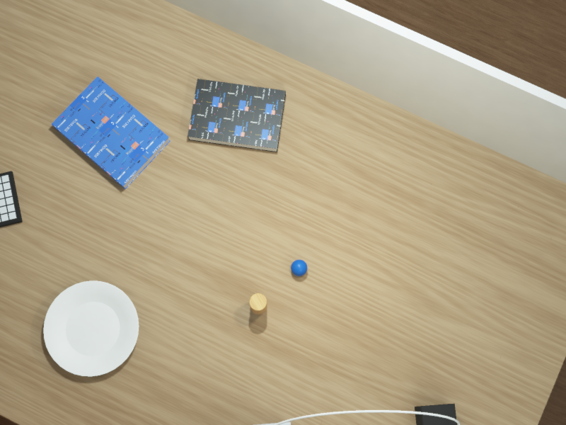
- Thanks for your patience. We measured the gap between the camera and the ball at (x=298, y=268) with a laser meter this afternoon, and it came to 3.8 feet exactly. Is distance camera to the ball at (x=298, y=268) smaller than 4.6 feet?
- yes
